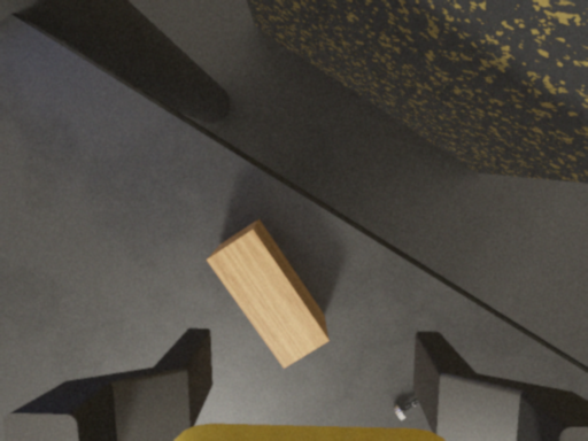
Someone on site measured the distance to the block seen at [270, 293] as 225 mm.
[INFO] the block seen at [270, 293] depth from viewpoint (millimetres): 225
